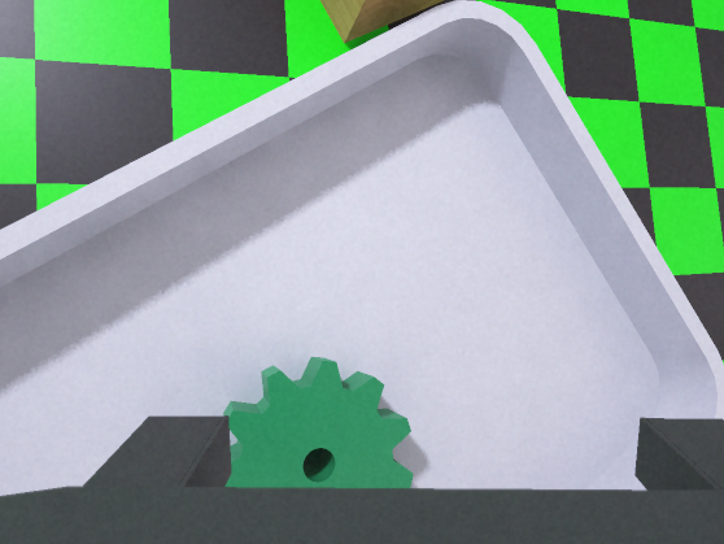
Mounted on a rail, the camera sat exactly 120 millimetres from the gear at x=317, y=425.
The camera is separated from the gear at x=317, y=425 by 120 millimetres.
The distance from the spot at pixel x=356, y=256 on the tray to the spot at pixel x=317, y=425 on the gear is 46 millimetres.
